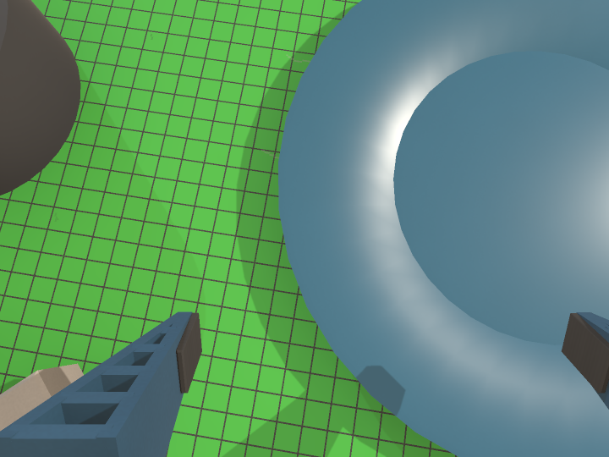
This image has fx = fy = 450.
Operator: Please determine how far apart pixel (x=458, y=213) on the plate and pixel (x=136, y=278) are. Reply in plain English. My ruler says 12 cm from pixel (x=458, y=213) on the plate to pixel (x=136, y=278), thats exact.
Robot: Straight line: 12 cm.
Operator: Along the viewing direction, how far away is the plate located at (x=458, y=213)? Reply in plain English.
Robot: The camera is 16.6 cm from the plate located at (x=458, y=213).
